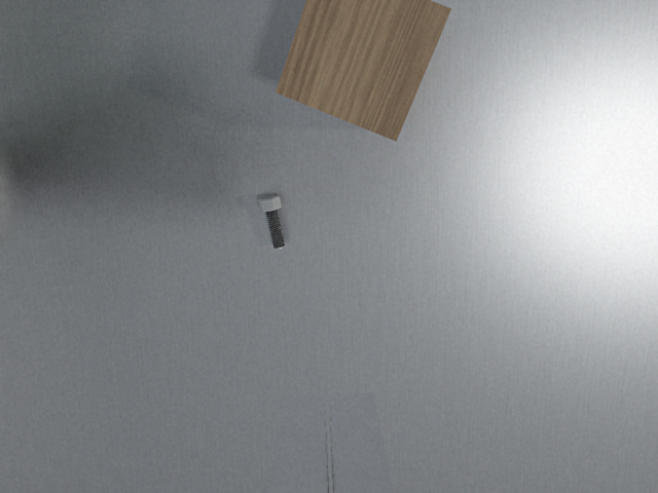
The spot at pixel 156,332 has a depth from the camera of 11.9 inches.
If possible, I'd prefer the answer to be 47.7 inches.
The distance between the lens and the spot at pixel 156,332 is 11.9 inches.
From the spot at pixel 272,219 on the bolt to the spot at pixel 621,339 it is 6.9 inches.
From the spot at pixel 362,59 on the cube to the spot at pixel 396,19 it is 0.7 inches.
